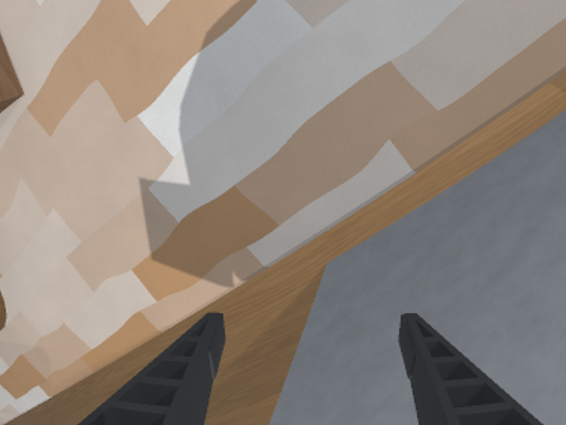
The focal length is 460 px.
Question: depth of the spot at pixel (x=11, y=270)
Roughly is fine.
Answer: 0.23 m

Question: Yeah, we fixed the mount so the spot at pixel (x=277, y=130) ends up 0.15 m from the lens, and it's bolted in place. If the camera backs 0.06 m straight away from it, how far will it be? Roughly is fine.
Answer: 0.21 m

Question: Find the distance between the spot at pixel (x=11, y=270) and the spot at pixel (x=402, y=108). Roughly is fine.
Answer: 0.22 m

